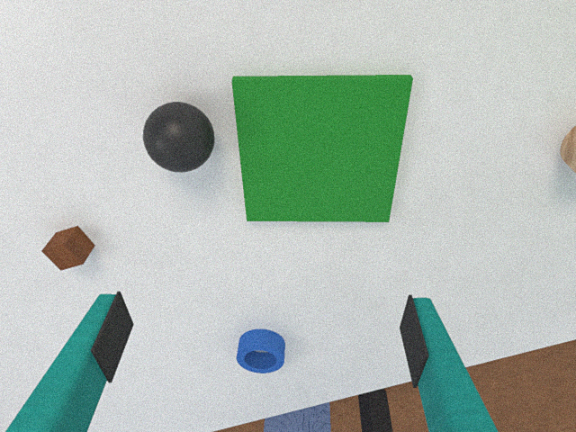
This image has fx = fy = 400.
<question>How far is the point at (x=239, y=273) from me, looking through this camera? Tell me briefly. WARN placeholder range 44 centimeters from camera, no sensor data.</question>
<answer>The point at (x=239, y=273) is at a depth of 34.8 centimeters.</answer>
